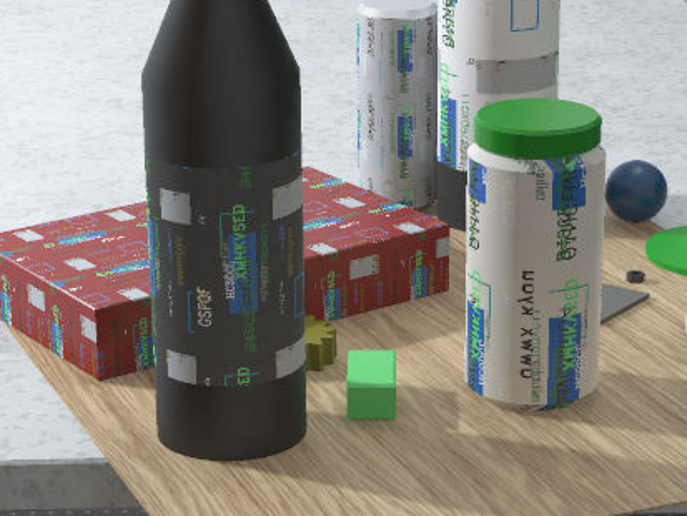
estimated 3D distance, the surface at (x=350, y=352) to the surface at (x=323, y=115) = 53.6 cm
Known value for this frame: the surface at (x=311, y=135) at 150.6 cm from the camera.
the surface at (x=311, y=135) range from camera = 150.6 cm
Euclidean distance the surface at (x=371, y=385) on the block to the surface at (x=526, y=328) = 7.7 cm
